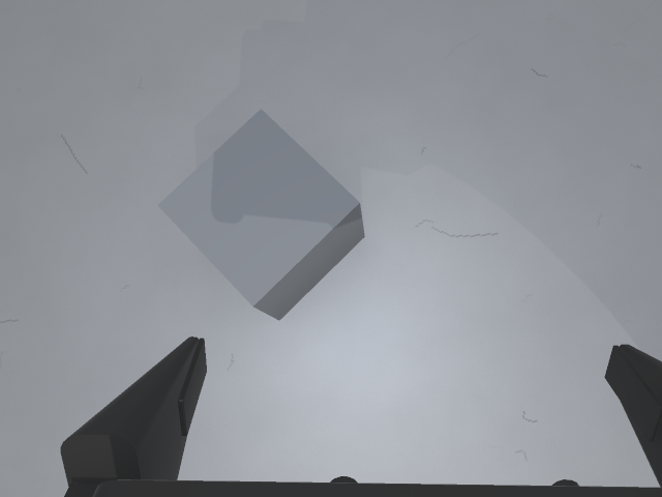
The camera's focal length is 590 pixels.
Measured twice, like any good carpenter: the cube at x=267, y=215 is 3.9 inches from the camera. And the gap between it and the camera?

According to the information above, 3.9 inches.

